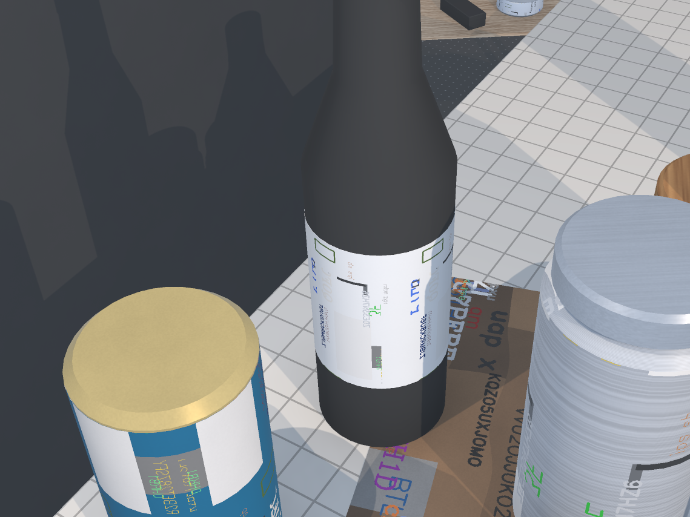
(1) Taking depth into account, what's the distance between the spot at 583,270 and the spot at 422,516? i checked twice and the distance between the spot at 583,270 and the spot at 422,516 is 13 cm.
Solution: 13 cm
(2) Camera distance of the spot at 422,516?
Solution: roughly 35 cm
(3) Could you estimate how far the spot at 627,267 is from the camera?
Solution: roughly 26 cm
